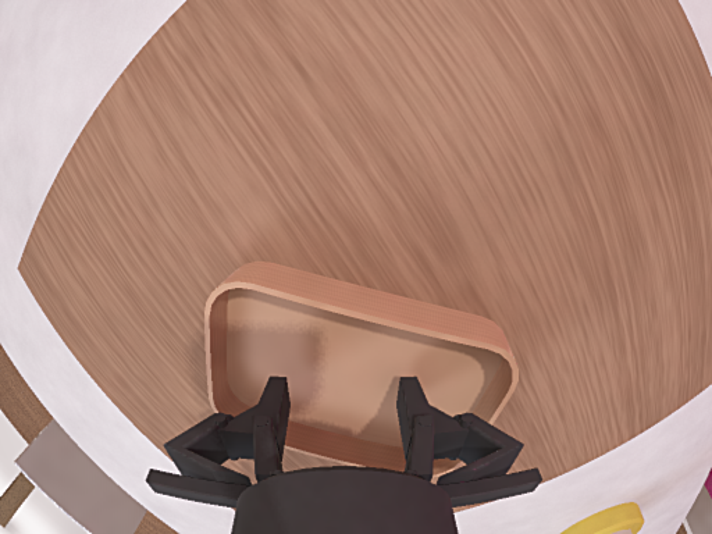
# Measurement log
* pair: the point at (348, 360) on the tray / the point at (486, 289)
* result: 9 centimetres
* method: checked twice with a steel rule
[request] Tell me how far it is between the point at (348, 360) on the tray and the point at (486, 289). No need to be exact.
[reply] 9 centimetres
